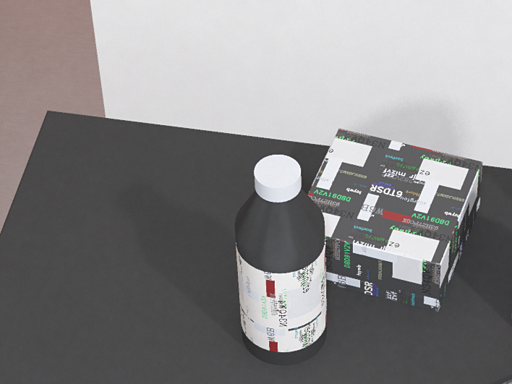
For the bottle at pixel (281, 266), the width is 0.06 m.
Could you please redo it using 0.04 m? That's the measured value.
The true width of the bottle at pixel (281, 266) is 0.04 m.
